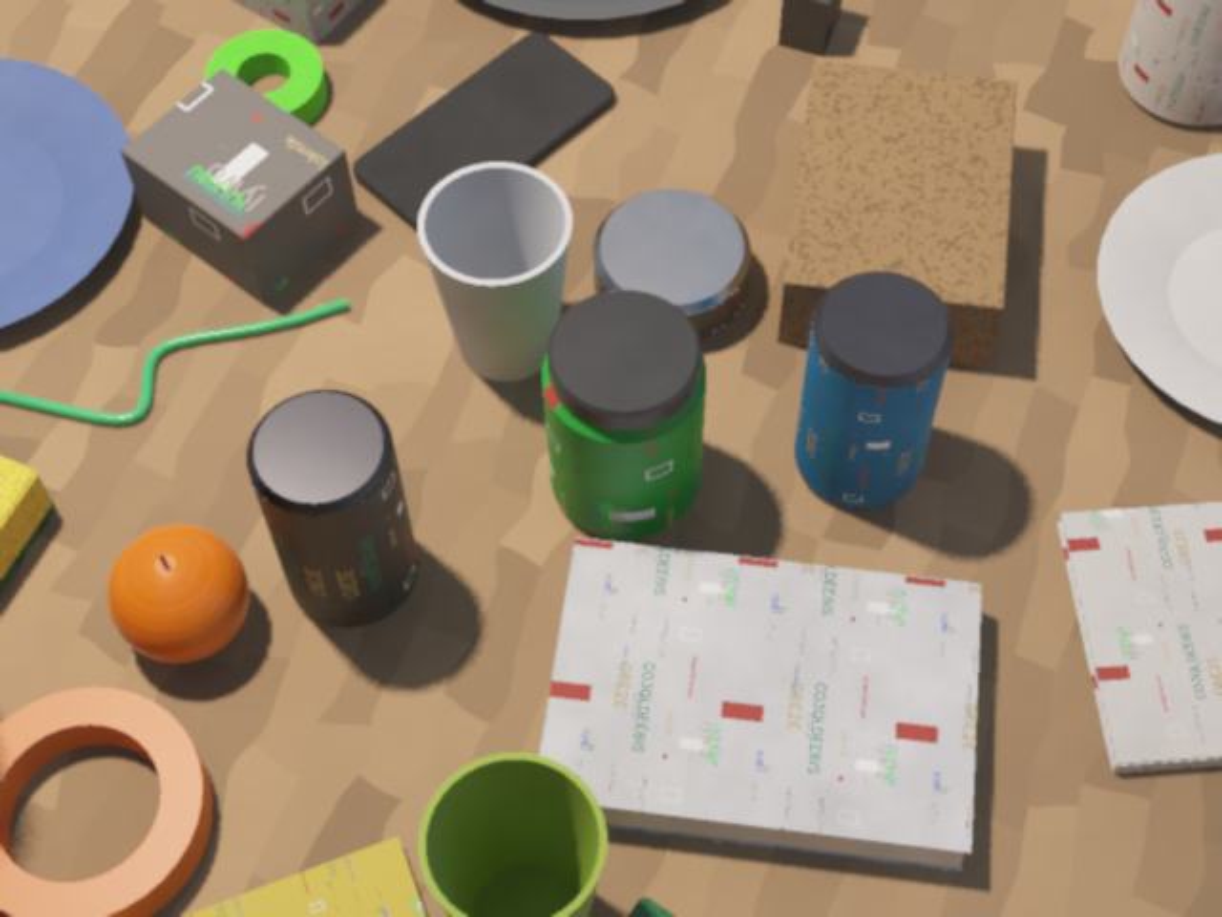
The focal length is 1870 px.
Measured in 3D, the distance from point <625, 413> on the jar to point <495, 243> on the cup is 179 millimetres.
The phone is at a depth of 1078 millimetres.
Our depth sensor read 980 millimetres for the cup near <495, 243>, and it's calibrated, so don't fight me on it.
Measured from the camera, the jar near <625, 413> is 843 millimetres away.
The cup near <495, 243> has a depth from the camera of 980 millimetres.
